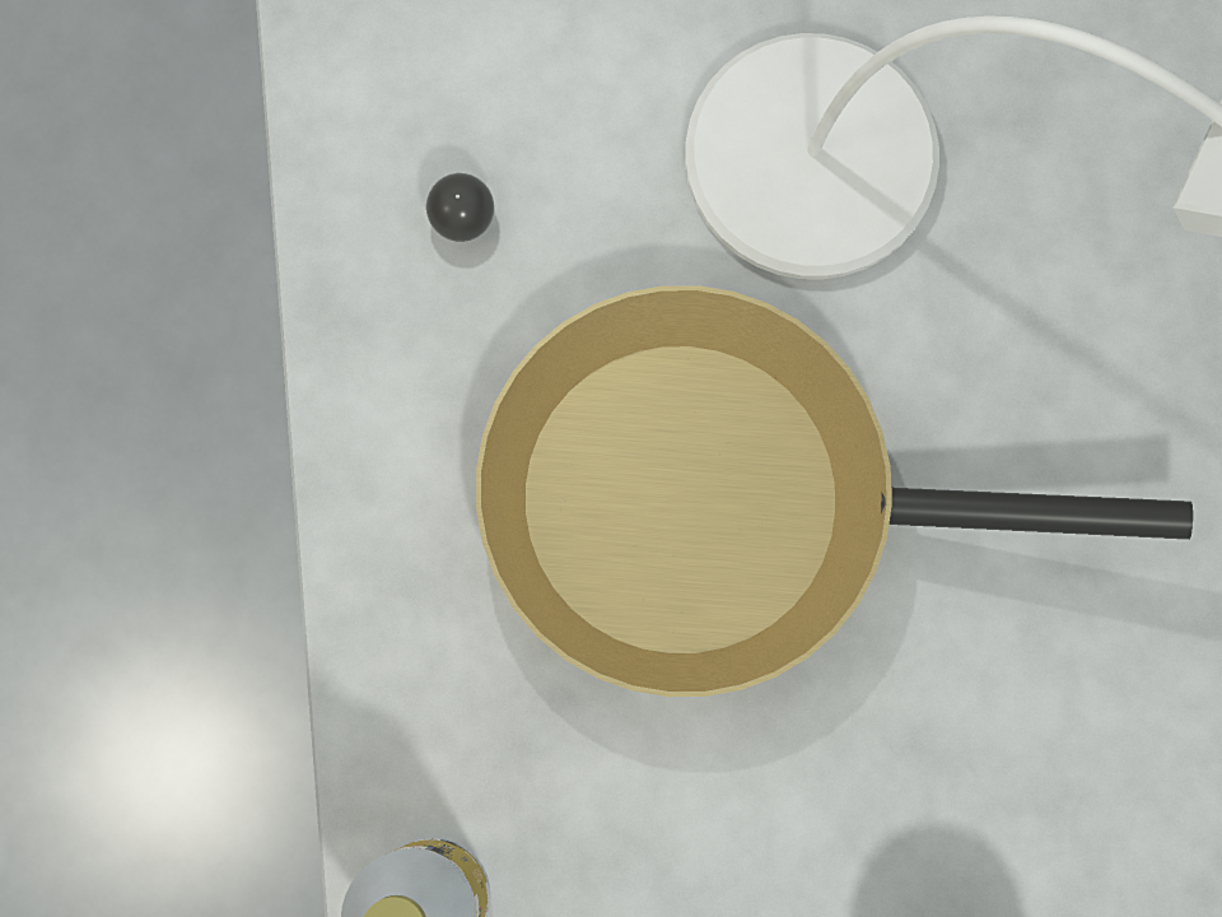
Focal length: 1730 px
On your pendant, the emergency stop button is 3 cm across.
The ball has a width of 4 cm.
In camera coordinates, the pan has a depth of 104 cm.
